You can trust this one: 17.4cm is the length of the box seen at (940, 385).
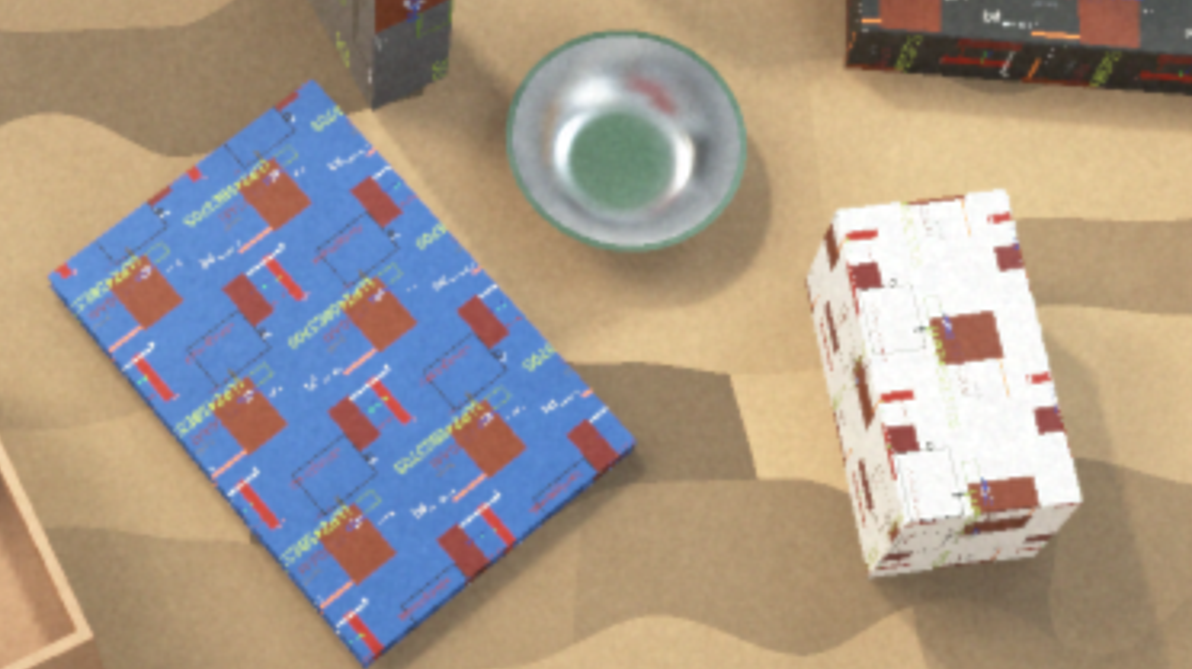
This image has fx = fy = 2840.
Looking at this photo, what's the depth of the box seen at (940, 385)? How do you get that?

Physical size = 17.4 cm (from the question)
Edges: (903, 204), (979, 561)
Size in pixels = √((979 − 903)² + (561 − 204)²) = 365 px
Depth = focal length × physical size / size in pixels = 2840 × 17.4 / 365 = 135.4 cm
